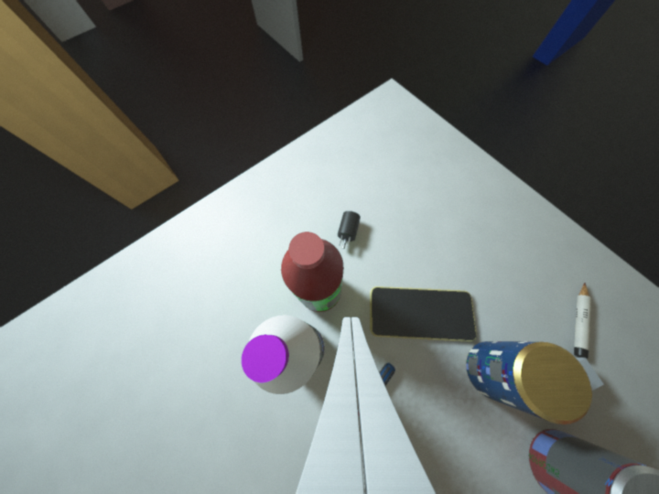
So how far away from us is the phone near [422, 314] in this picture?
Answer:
~376 mm
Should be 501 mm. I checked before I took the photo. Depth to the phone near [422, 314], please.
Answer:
501 mm
